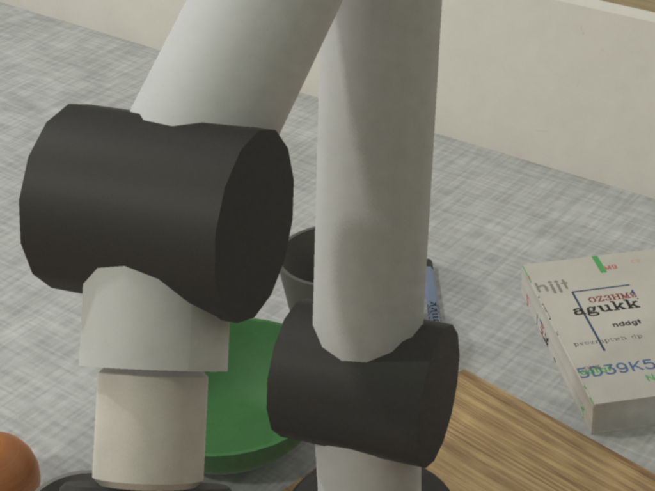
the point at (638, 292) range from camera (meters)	1.078
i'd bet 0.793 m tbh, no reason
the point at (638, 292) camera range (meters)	1.078
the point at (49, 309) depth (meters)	1.146
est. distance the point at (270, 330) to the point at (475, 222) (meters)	0.286
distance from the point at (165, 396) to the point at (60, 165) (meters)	0.107
